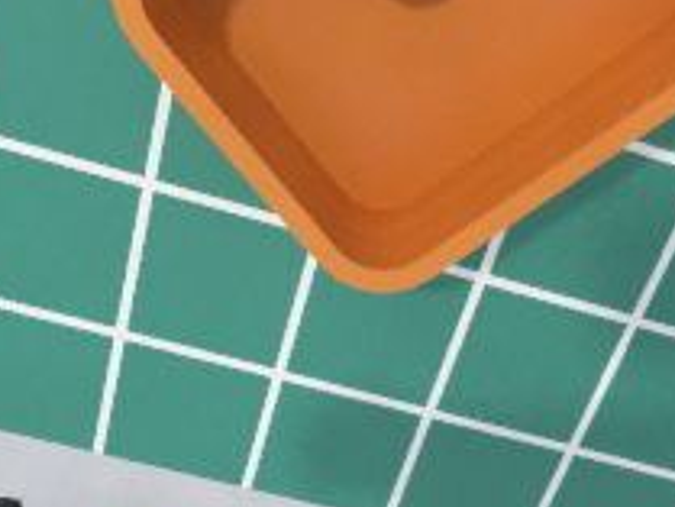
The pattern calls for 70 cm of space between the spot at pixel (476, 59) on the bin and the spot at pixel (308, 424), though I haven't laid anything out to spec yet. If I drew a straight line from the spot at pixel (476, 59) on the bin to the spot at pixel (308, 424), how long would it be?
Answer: 14.1 cm
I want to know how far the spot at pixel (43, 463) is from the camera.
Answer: 138.1 cm
